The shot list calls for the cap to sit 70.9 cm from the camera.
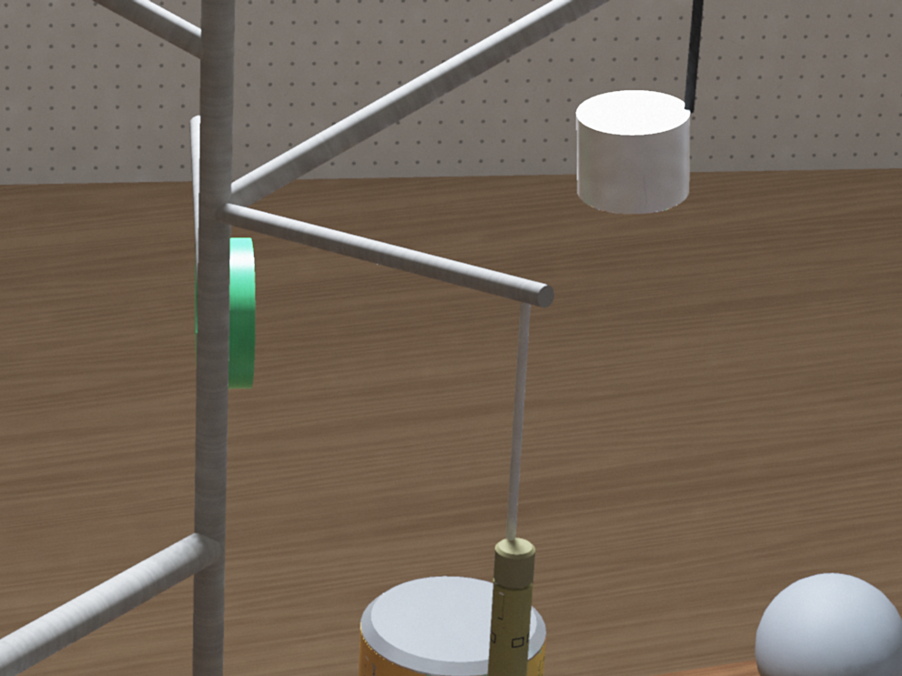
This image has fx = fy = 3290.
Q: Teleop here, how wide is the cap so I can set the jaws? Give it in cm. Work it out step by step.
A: Distance from the camera ≈ 109.6 cm
Edge pixels: (577, 152), (689, 152)
Size in pixels = 689 - 577 = 112 px
Physical size = distance from the camera × size in pixels / focal length = 109.6 × 112 / 3290 = 3.7 cm
